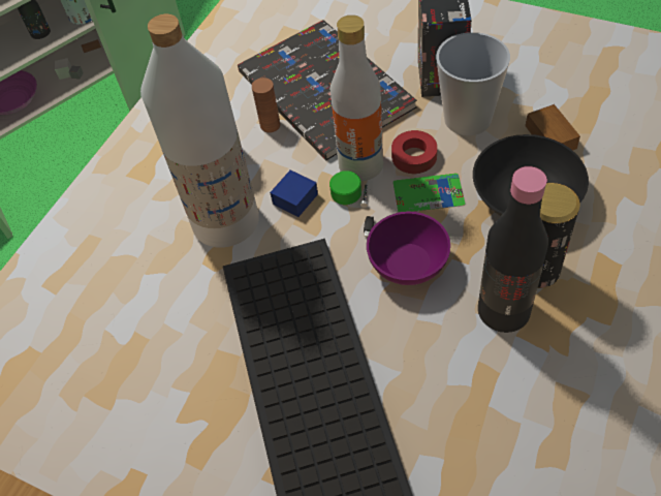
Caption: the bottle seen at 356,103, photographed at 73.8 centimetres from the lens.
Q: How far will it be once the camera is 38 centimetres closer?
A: 35.8 centimetres
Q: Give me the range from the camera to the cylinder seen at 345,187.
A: 80.3 centimetres
